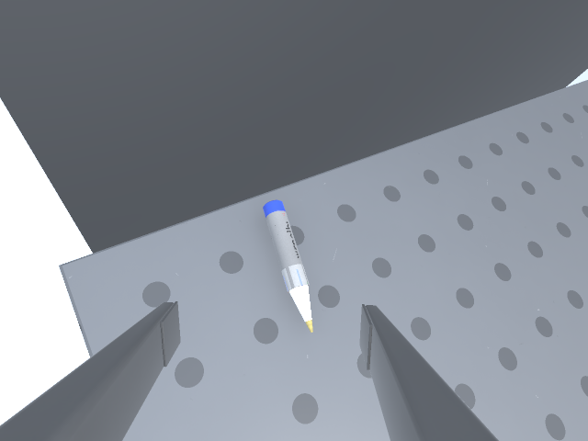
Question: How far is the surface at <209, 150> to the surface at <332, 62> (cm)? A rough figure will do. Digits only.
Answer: 23

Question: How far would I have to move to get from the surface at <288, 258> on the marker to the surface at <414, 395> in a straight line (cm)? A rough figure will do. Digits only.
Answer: 16

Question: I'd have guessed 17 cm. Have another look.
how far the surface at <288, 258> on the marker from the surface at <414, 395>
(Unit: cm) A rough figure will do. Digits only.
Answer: 16

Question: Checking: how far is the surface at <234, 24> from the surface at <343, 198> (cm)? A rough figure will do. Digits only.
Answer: 24

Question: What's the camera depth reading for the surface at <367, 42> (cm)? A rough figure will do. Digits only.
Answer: 53

